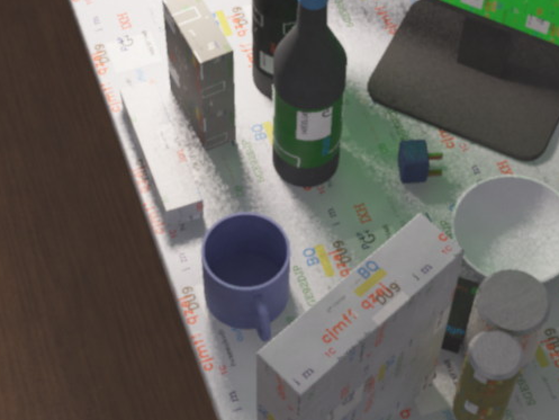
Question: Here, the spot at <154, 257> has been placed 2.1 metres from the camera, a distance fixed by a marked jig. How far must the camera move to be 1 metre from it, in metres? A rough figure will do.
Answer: 1.1 metres

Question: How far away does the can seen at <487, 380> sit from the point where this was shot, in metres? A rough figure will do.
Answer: 1.2 metres

